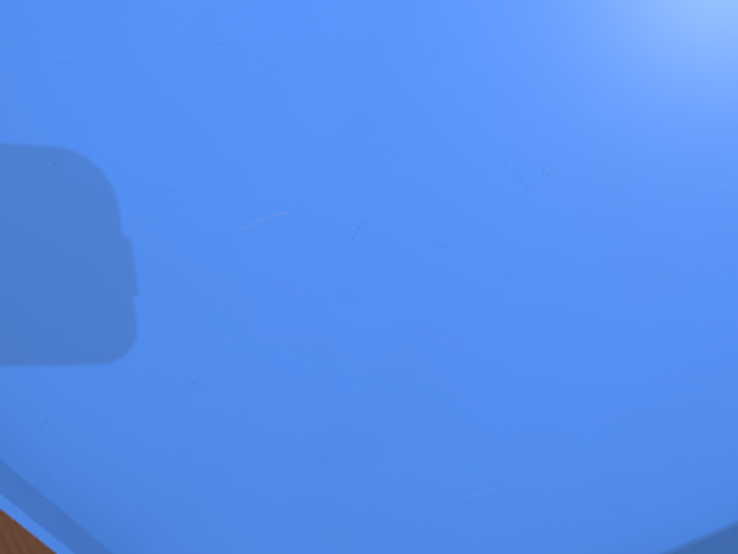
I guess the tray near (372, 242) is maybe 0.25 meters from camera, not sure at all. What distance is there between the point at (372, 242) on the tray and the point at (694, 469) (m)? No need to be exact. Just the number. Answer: 0.12
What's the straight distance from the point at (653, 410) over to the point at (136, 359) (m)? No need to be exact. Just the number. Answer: 0.14
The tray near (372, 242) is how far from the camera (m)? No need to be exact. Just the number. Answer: 0.18
